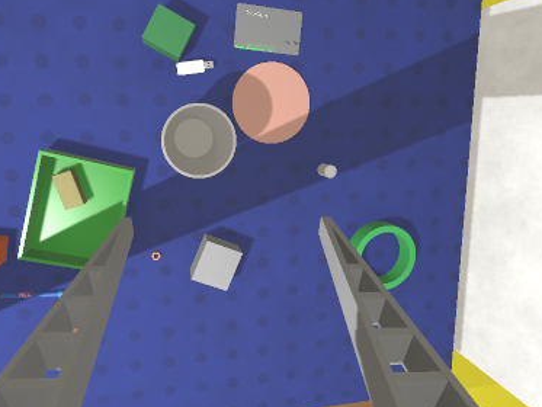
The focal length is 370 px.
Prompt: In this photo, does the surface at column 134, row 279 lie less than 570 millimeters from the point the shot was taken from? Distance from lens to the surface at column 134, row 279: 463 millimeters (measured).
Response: yes

